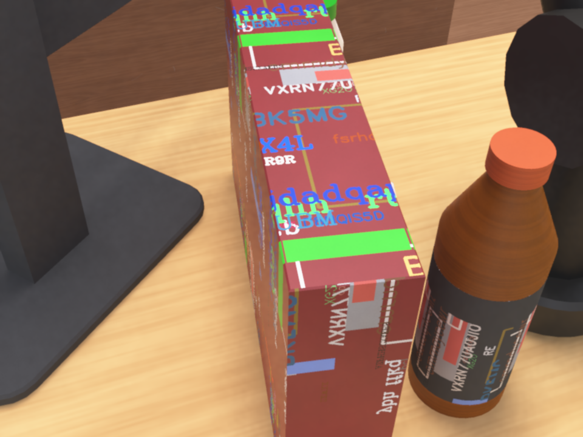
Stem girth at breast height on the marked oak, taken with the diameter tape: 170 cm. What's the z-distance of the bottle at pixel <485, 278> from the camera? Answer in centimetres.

37.8 cm

